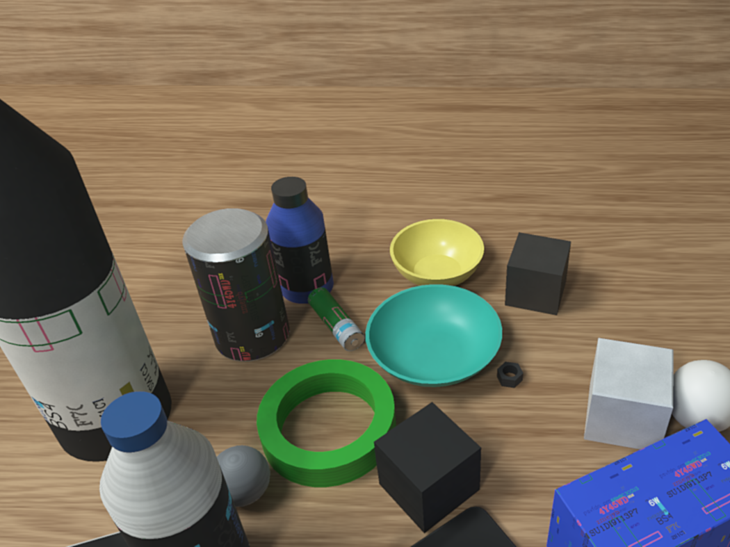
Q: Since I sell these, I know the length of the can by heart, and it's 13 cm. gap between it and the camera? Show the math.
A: Actual span = 13.0 cm (given)
Edges: (218, 210), (256, 359)
Span in the image = √((256 - 218)² + (359 - 210)²) = 154 px
Focal length ≈ 740 px
Distance = focal length · actual span / span in the image = 740 · 13.0 / 154 = 62.5 cm
